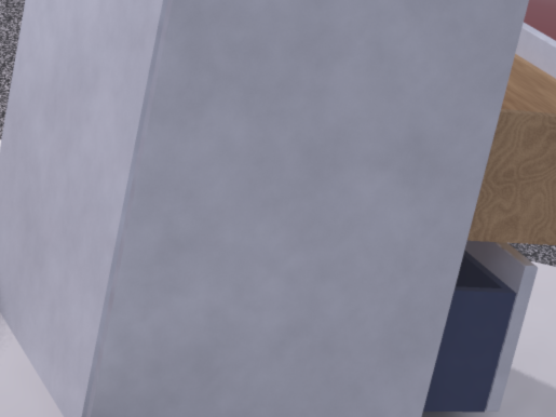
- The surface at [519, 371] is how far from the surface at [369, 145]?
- 0.39 meters
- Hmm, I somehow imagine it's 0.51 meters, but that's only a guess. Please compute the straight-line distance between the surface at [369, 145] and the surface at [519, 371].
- 0.39 meters
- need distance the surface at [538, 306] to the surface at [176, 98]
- 0.66 meters
